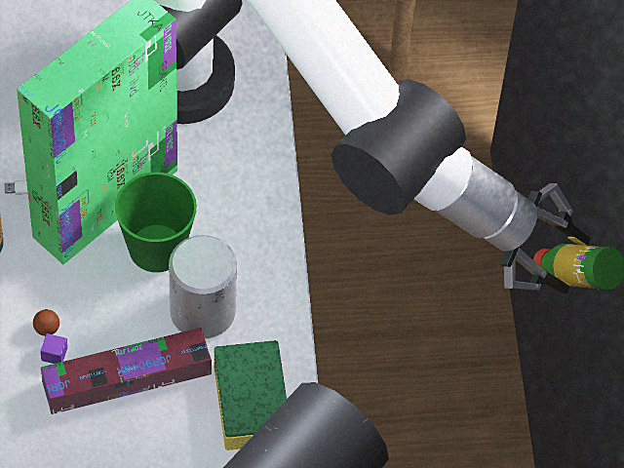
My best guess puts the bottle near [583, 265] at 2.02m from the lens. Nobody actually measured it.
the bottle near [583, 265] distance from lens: 2.67m
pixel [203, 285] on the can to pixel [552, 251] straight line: 0.38m
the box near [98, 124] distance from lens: 2.72m
